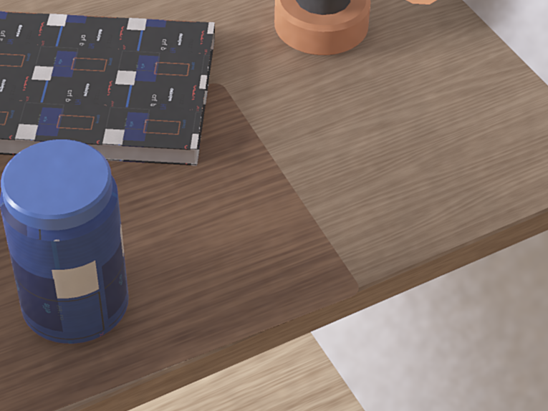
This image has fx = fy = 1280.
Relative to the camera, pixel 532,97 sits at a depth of 112.2 cm.
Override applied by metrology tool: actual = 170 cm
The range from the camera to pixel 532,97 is 170 cm.
